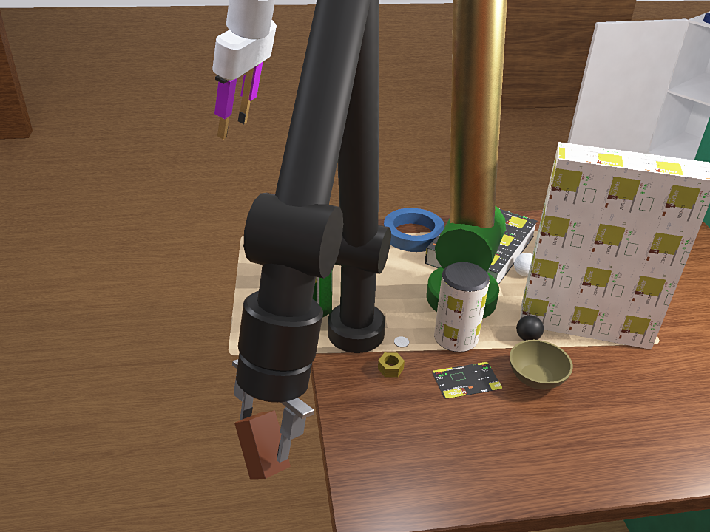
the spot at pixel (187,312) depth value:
228 cm
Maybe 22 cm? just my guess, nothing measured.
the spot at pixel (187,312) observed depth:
228 cm
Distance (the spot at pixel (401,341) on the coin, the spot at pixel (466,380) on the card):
11.5 cm
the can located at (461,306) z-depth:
94.5 cm
